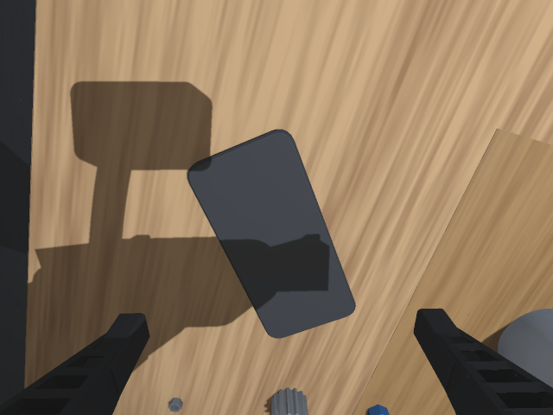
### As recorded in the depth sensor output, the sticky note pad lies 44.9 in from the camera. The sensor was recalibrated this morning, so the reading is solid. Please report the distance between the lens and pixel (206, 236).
~8 in

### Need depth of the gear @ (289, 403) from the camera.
~9.4 in

